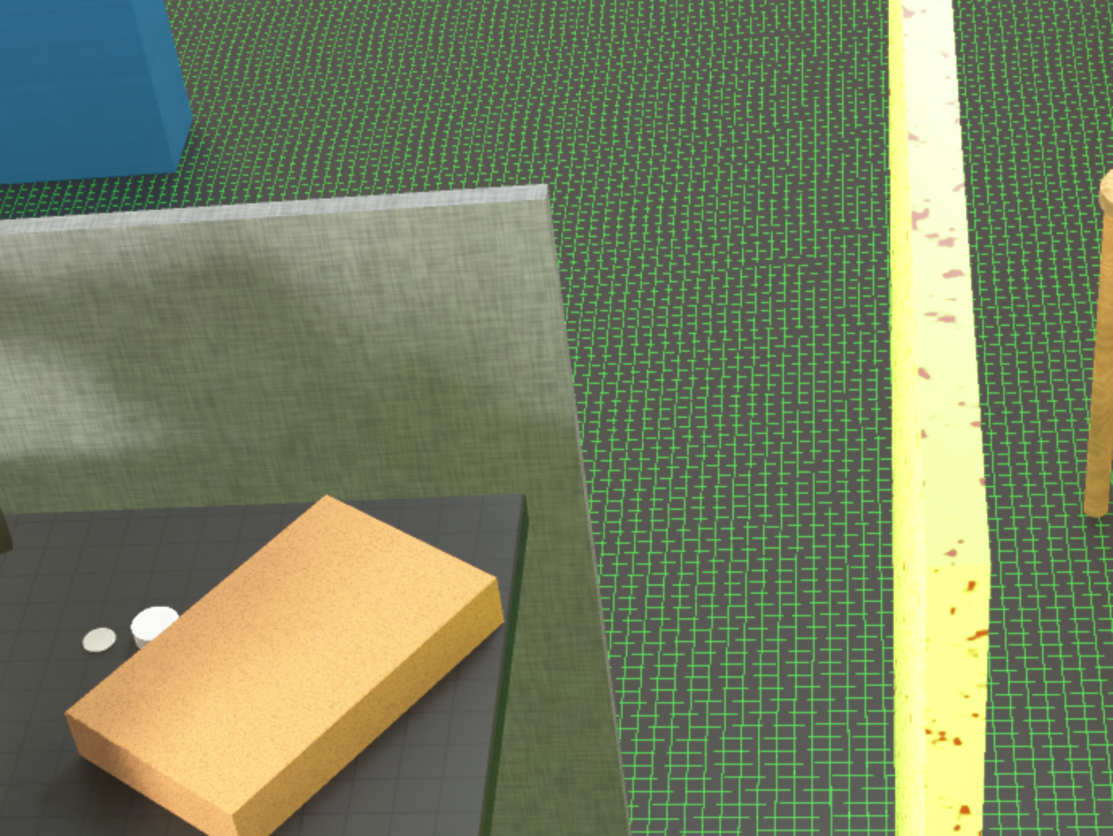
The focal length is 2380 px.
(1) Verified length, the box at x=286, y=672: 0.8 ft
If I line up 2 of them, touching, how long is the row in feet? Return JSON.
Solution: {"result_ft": 1.6}
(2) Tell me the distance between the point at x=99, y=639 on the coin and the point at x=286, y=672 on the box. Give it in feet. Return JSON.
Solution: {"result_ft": 0.5}
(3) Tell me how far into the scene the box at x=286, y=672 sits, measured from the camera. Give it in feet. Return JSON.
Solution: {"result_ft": 4.8}
